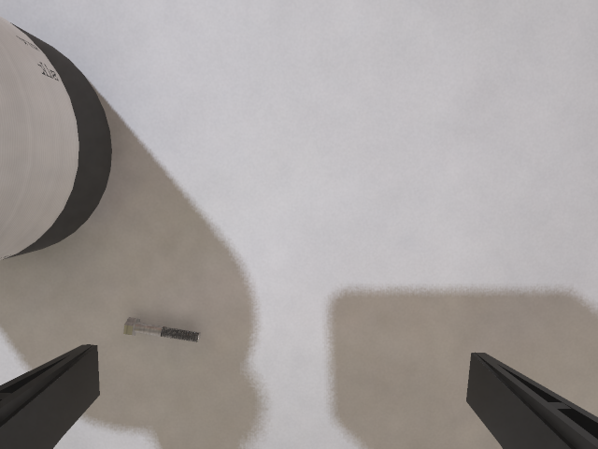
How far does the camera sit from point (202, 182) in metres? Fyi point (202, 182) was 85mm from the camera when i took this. 0.085 m
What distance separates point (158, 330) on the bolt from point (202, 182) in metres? Roughly 0.039 m
